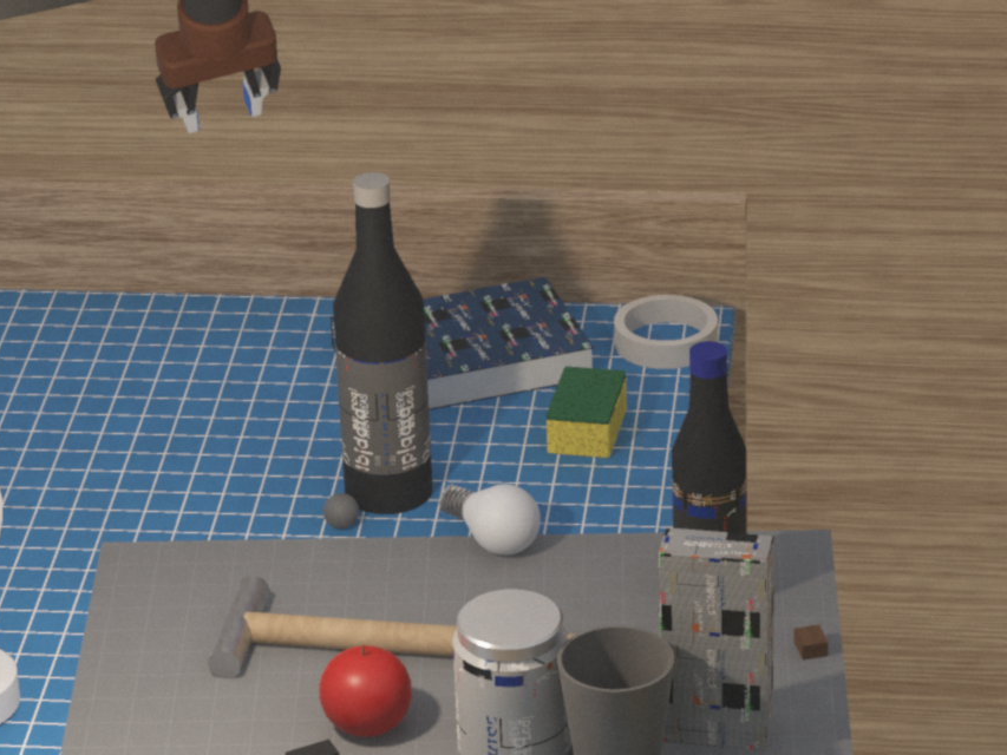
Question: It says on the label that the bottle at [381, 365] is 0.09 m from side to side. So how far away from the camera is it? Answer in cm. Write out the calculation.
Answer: Actual size ~ 9.0 cm (given)
Endpoints: (335, 346), (426, 340)
Apparent size = sqrt((426 - 335)**2 + (346 - 340)**2) = 91 px
Focal length ~ 3920 px
Depth = focal length * actual size / apparent size = 3920 * 9.0 / 91 = 387.7 cm
